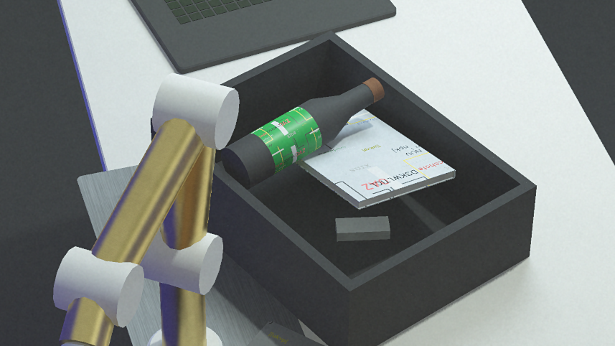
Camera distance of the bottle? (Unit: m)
2.62 m.
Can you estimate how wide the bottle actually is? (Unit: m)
0.06 m.
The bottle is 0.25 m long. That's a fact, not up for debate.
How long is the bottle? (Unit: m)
0.25 m.
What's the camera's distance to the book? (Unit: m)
2.78 m.
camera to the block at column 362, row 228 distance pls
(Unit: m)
2.81 m.
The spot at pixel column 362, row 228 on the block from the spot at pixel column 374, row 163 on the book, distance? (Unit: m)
0.09 m.
